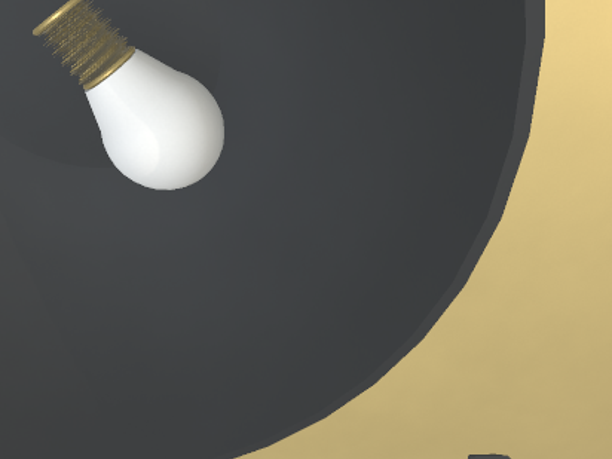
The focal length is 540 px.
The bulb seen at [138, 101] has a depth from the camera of 13cm.
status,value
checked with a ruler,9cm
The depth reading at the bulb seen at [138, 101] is 9cm.
